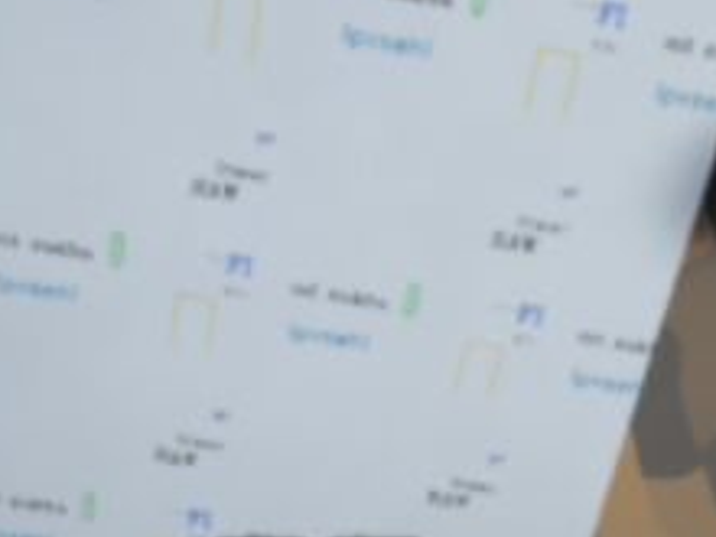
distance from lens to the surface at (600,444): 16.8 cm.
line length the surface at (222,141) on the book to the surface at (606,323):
7.3 cm
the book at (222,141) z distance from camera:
14.8 cm
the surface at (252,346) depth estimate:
16 cm
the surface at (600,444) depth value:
16.8 cm
